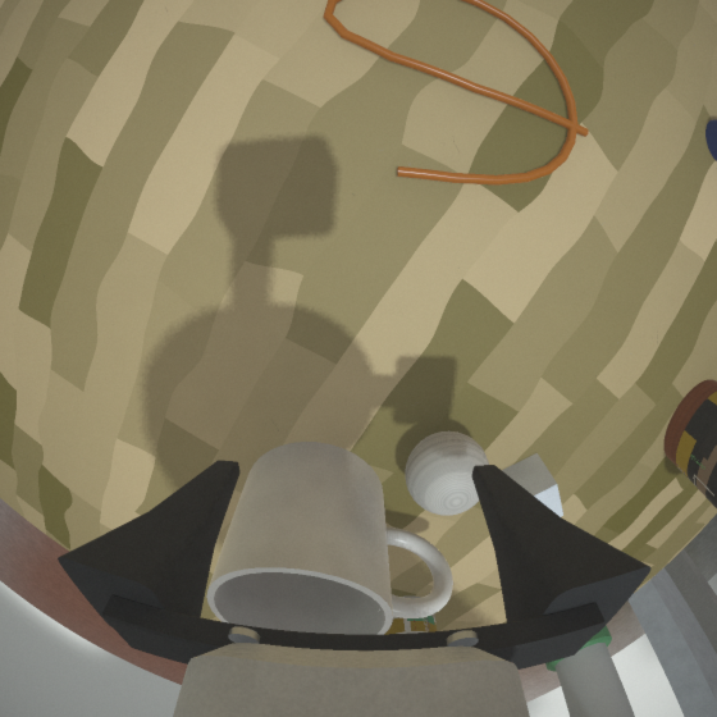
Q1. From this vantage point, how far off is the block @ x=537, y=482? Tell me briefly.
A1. Maybe 16.7cm.

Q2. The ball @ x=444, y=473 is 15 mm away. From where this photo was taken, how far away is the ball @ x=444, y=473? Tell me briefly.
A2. I think there's been a mix-up: it looks like 14.6cm, not 15 mm.

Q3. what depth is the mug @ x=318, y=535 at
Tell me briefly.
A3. Roughly 12.5cm.

